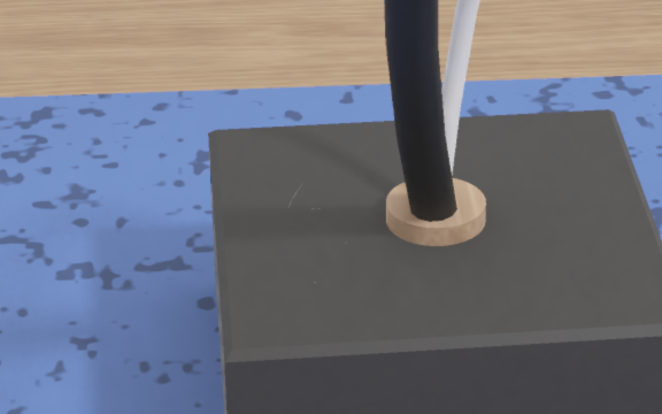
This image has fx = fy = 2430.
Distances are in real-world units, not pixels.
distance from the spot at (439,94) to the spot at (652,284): 7.1 cm.
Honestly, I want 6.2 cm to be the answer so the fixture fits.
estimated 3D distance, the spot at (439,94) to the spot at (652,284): 7.1 cm.
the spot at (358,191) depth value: 59.4 cm.
